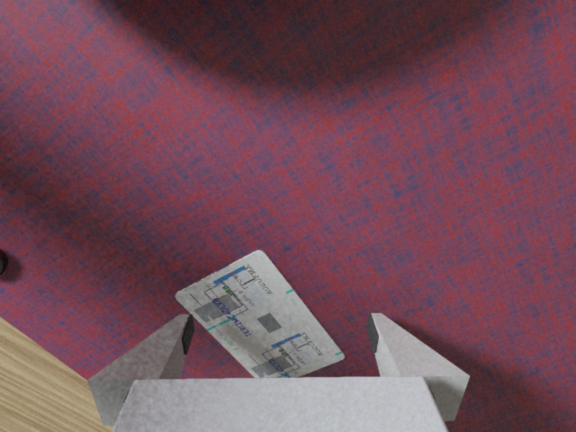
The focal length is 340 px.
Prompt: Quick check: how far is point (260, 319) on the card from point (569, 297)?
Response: 15.5 centimetres

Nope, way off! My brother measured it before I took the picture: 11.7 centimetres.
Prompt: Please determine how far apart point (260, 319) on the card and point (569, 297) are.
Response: 11.7 centimetres

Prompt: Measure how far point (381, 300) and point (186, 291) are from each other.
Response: 7.4 centimetres

